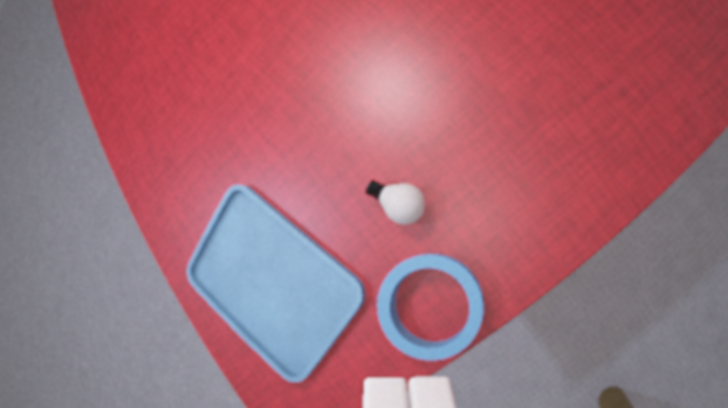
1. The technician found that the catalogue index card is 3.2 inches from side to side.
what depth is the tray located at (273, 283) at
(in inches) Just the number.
17.4
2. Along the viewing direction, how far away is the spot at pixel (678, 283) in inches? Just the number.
36.5
